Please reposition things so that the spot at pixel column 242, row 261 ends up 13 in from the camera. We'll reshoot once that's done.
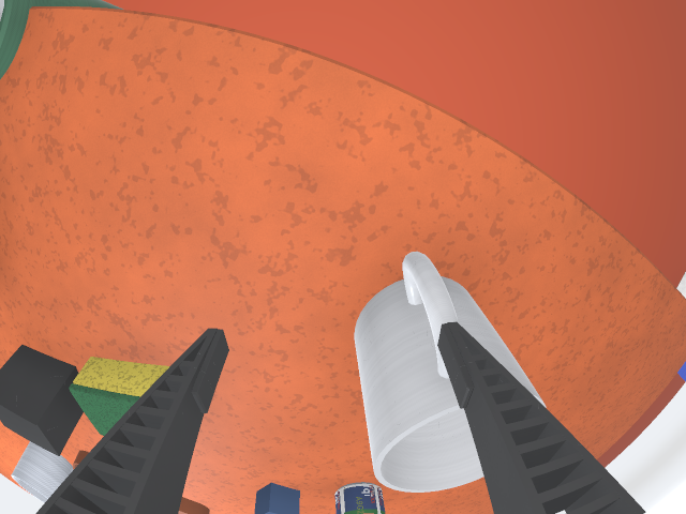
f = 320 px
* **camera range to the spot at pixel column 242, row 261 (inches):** 6.8
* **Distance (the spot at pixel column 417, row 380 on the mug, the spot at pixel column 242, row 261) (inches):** 4.4
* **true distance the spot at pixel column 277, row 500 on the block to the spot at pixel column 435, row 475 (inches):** 8.8
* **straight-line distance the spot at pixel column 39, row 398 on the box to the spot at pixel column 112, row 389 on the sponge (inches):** 3.4
